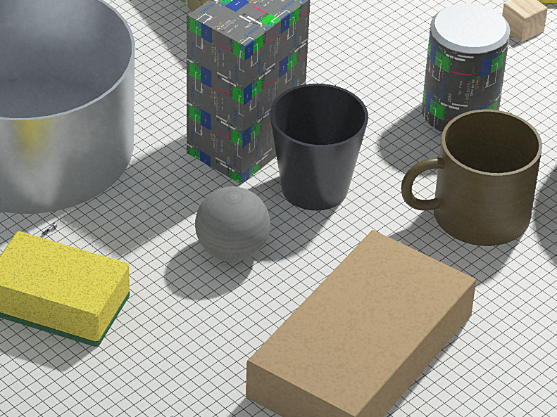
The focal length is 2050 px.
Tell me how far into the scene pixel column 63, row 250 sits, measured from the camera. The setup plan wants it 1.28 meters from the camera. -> about 1.78 meters
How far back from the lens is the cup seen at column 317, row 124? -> about 1.9 meters
